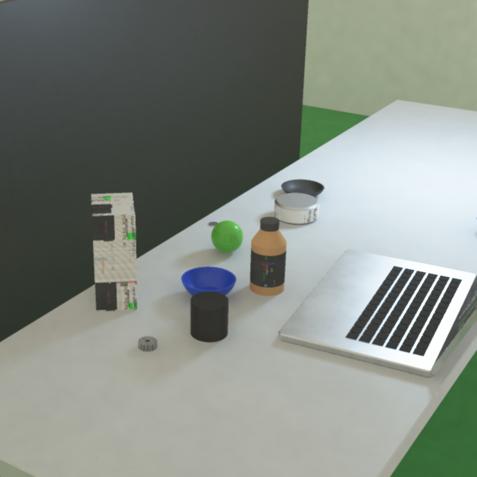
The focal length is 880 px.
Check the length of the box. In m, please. 0.18
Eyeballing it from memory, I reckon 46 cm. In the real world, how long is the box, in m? 0.18
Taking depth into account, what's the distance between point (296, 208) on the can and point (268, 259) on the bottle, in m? 0.3
